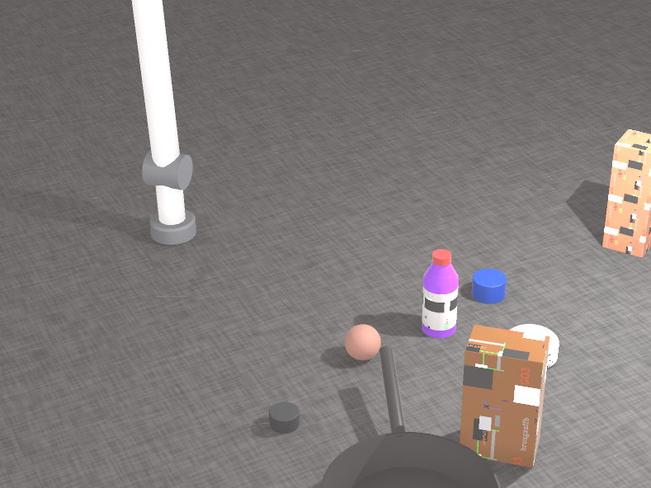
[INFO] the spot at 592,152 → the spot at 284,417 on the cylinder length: 105 cm
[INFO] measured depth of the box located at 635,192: 219 cm
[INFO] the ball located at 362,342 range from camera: 197 cm
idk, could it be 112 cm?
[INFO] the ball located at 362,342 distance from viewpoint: 197 cm
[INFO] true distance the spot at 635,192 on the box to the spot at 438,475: 70 cm
